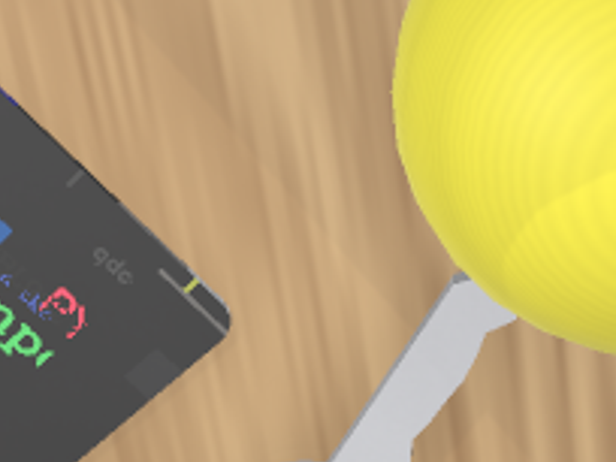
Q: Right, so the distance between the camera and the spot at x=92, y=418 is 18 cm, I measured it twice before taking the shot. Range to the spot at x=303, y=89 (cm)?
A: 15.8 cm.
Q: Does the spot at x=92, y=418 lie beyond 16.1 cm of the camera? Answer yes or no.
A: Yes.
